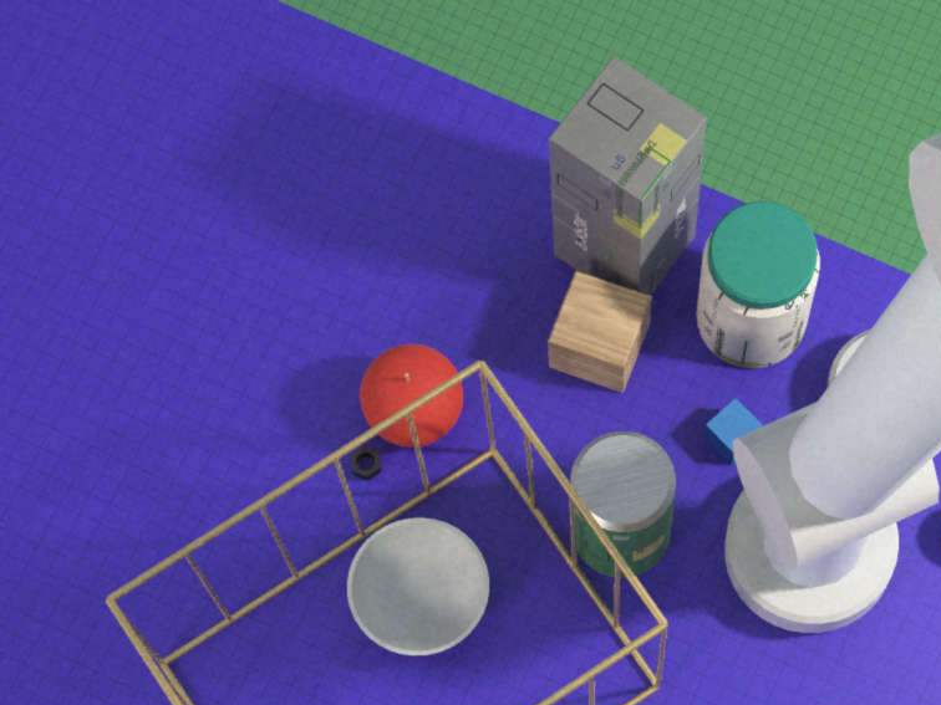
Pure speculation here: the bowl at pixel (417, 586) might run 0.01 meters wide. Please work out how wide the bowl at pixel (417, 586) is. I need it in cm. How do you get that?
Depth ≈ 156.9 cm
Opposite edges: (347, 586), (488, 586)
Apparent span = 488 - 347 = 141 px
Focal length ≈ 2380 px
Physical span = depth · apparent span / focal length = 156.9 · 141 / 2380 = 9.3 cm
